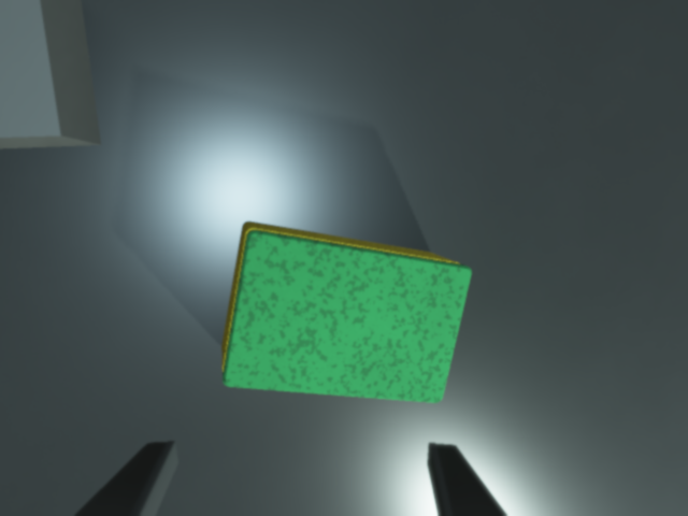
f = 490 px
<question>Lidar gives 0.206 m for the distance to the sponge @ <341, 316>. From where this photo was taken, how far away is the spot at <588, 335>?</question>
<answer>about 0.293 m</answer>
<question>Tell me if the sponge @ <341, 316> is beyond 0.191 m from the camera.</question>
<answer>yes</answer>
